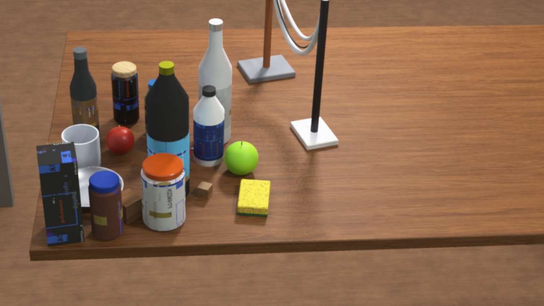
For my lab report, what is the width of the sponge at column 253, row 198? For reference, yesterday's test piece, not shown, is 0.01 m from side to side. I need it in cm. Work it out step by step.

Distance ≈ 192.2 cm
Edge pixels: (238, 197), (269, 199)
Span in pixels = √((269 − 238)² + (199 − 197)²) = 31 px
Focal length ≈ 910 px
Real span = distance × span in pixels ÷ focal length = 192.2 × 31 ÷ 910 = 6.5 cm
